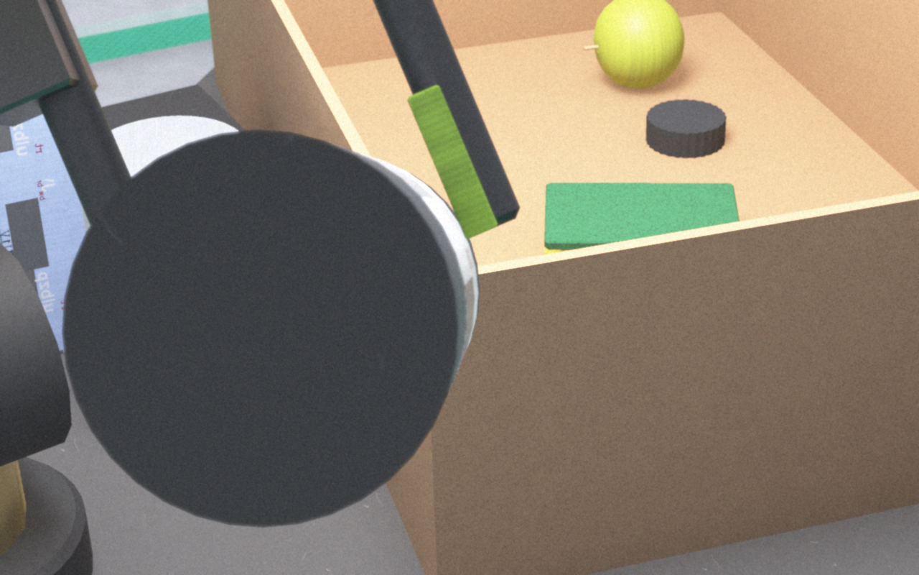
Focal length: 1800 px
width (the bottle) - 0.06 m.
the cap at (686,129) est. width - 0.052 m.
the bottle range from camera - 0.271 m.
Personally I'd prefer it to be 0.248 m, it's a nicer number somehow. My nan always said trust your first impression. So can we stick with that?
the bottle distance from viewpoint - 0.271 m.
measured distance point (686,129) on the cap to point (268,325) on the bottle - 0.929 m.
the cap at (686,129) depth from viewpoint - 1.177 m.
